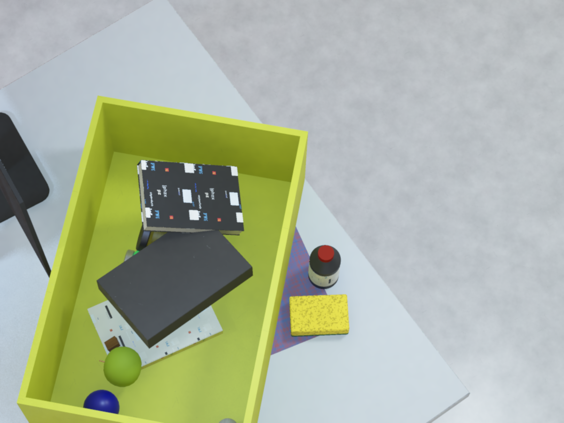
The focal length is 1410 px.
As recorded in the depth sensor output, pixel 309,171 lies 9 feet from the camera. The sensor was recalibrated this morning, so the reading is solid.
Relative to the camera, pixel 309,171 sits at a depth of 9 feet.
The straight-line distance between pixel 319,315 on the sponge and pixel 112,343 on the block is 1 foot.
